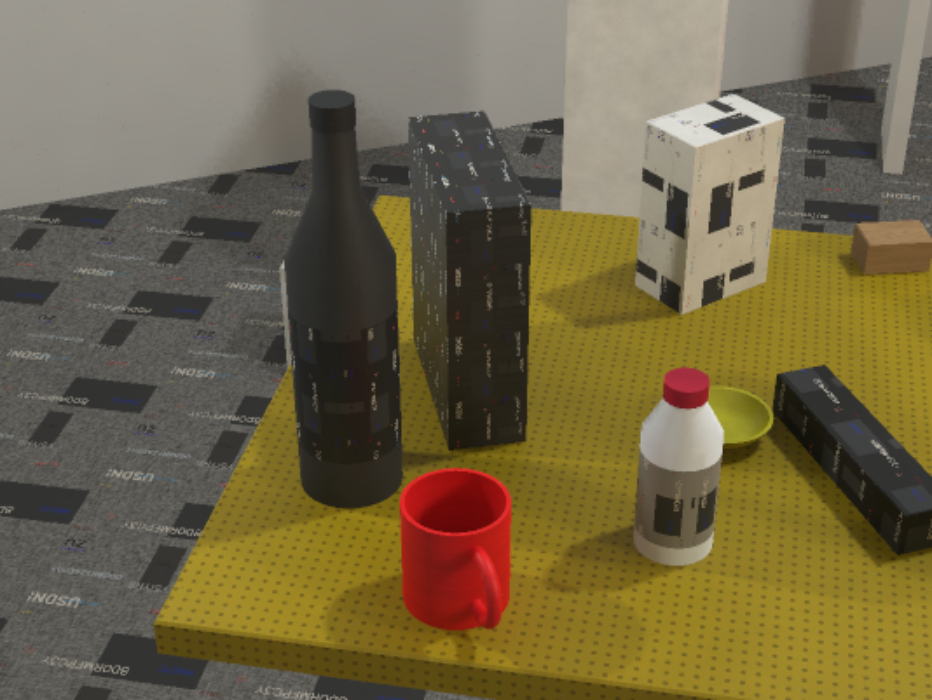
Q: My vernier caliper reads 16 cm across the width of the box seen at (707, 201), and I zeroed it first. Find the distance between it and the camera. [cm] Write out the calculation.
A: True size = 16.0 cm (given)
Edge pixels: (641, 196), (771, 211)
Apparent size = sqrt((771 - 641)^2 + (211 - 196)^2) = 131 px
Focal length: about 1630 px
Depth = focal length * true size / apparent size = 1630 * 16.0 / 131 = 199.1 cm
